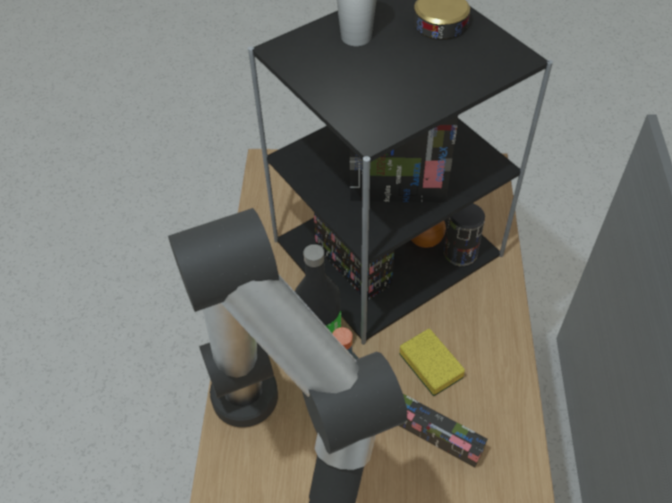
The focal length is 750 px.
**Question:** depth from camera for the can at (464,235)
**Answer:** 1.39 metres

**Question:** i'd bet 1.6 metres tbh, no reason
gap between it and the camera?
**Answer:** 1.39 metres

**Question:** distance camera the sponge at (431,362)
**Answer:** 1.317 metres

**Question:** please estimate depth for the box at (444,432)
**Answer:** 1.218 metres

